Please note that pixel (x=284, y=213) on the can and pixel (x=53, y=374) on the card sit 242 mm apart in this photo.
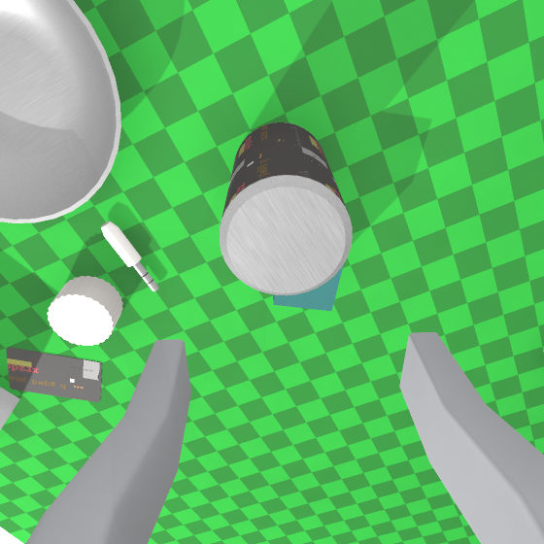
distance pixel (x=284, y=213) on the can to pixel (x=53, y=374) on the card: 242 mm.
